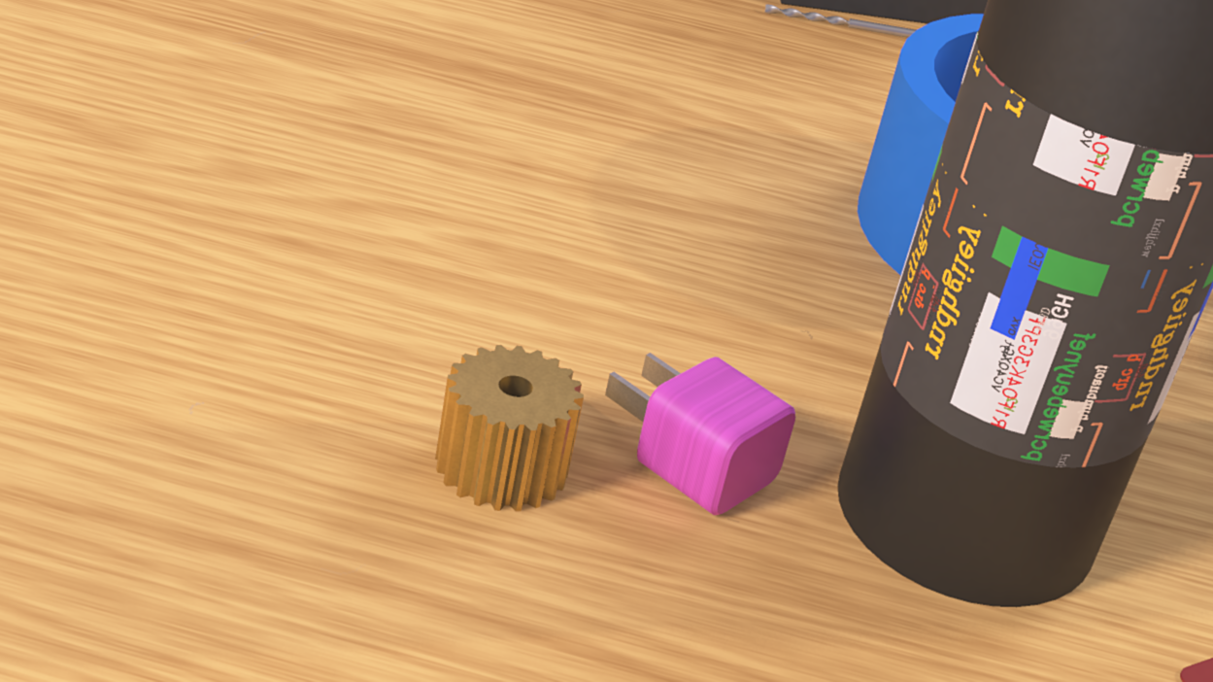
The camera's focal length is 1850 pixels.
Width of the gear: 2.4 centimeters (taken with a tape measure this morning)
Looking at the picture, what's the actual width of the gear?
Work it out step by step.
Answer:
Actual span = 2.4 cm (given)
No estimate is needed, so the answer is 2.4 cm.
